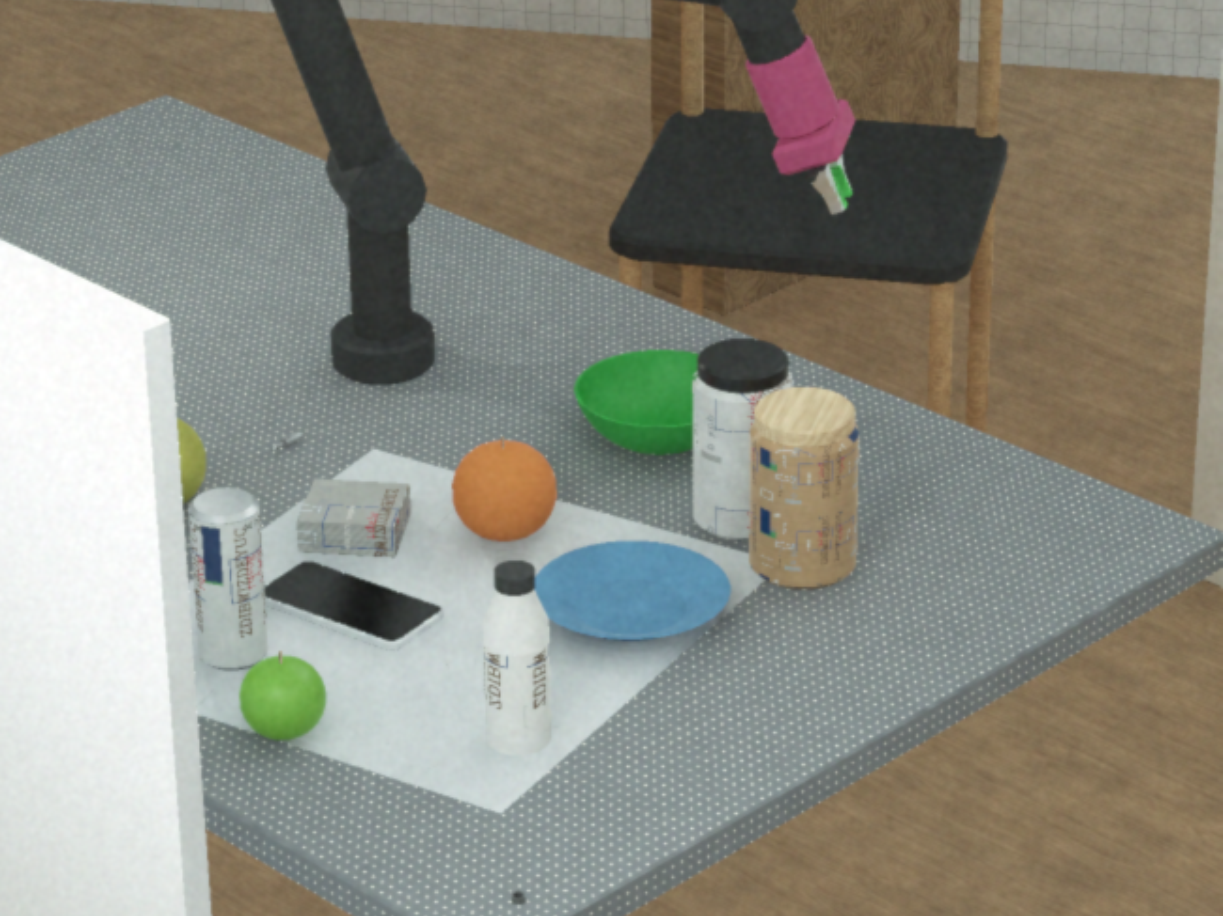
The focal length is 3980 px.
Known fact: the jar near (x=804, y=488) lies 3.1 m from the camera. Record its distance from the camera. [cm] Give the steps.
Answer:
Depth = 310.0 cm, as given
Answer: 310.0 cm
